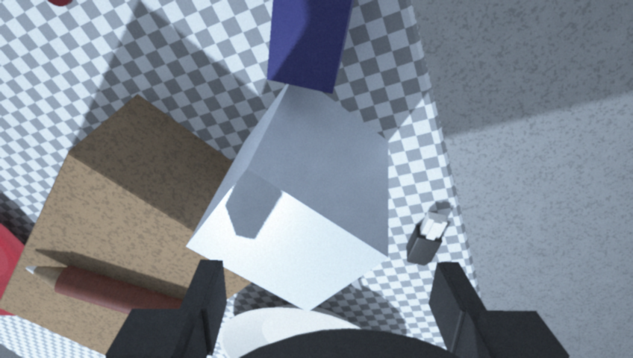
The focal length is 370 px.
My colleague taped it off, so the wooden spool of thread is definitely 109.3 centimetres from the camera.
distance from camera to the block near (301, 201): 13.2 centimetres
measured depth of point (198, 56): 19.3 centimetres
